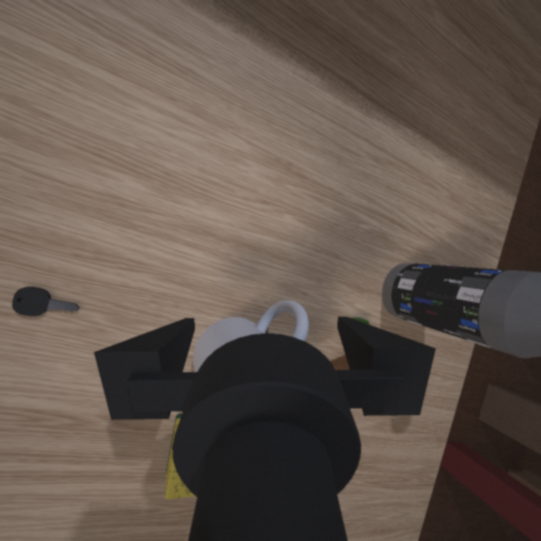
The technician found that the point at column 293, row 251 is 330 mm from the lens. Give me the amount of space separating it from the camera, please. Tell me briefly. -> 330 mm, as you mentioned.
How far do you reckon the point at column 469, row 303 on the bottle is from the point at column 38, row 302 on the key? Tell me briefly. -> Straight line: 412 mm.
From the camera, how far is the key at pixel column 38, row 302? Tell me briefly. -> 244 mm.
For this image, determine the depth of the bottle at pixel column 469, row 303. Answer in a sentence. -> That's 268 mm.
